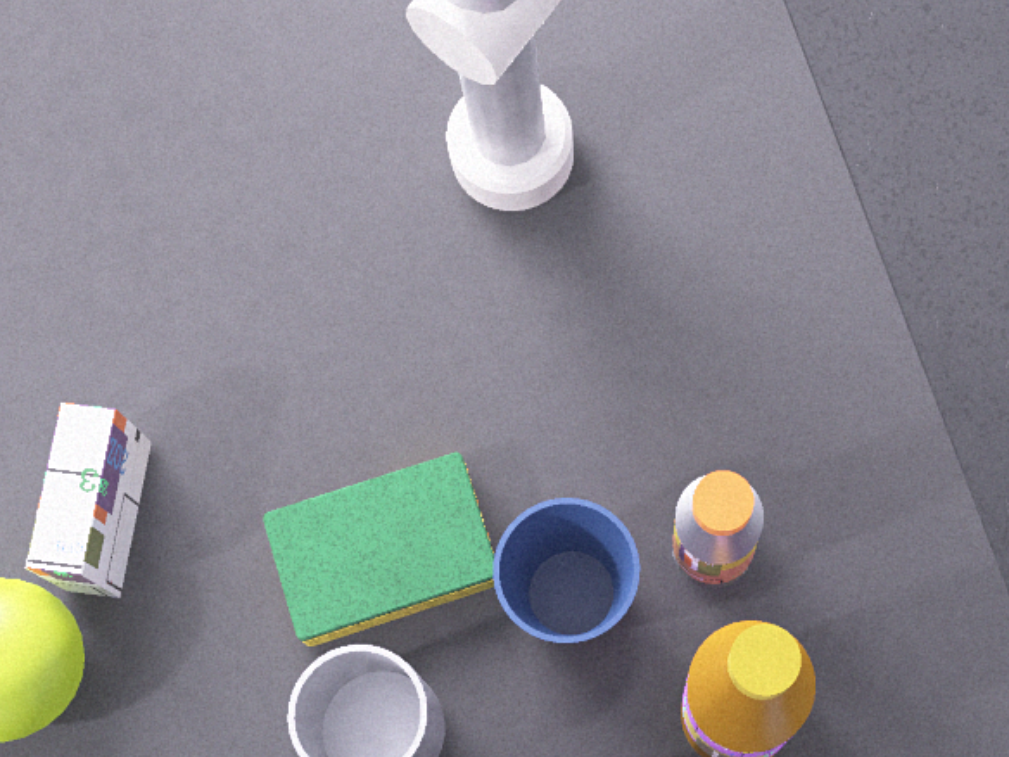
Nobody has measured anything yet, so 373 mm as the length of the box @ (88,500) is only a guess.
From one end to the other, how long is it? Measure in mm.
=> 95 mm
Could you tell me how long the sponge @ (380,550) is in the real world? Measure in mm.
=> 110 mm
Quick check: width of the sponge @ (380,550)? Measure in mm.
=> 76 mm
